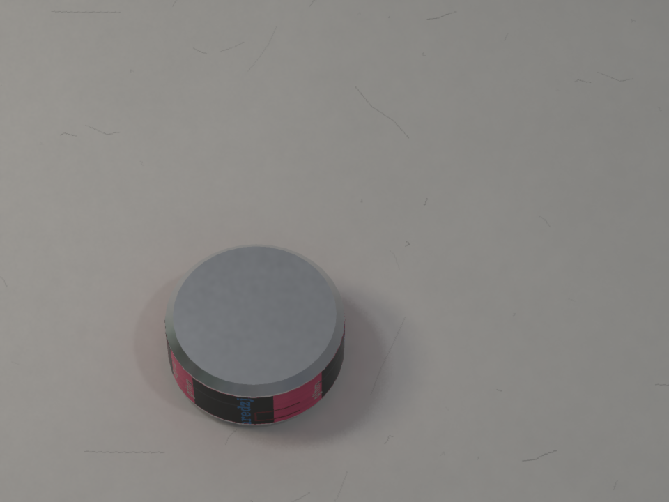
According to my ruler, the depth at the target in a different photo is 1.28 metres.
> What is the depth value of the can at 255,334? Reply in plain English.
About 0.92 metres.
